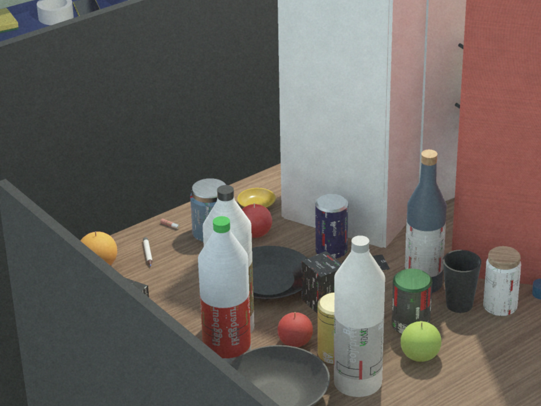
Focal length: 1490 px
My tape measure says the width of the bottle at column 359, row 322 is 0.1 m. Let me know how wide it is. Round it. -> 0.1 m
